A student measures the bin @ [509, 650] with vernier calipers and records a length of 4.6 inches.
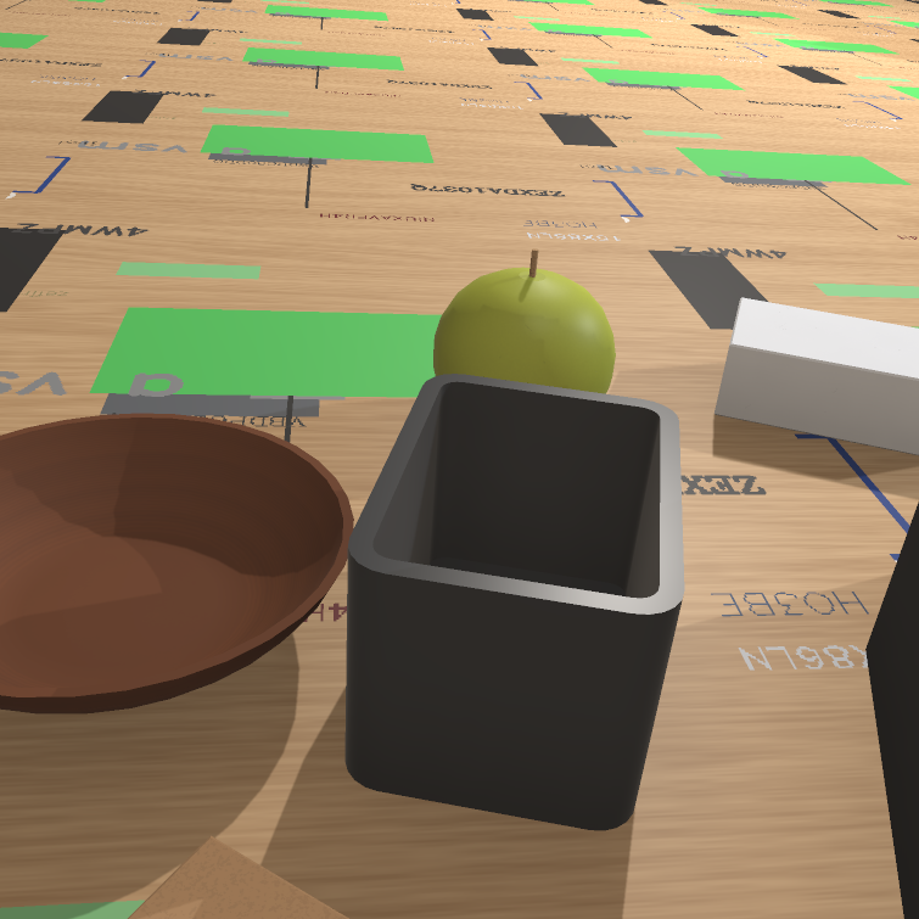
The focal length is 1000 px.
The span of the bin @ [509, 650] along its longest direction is 4.6 inches.
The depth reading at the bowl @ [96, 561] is 12 inches.
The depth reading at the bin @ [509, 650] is 8.4 inches.
